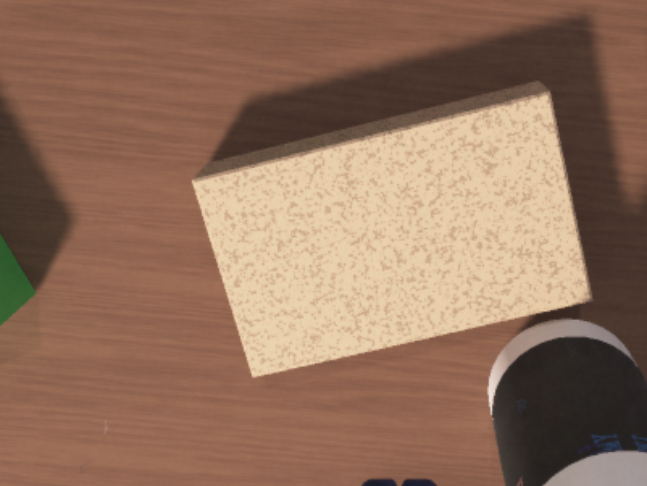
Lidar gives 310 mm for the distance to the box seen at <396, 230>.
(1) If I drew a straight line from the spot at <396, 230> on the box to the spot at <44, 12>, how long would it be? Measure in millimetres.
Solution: Roughly 136 mm.
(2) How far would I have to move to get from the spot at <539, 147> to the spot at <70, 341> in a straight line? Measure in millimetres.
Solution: Roughly 181 mm.
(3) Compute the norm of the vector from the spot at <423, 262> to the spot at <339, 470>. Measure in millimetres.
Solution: Roughly 99 mm.
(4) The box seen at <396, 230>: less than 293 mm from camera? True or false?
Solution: False.
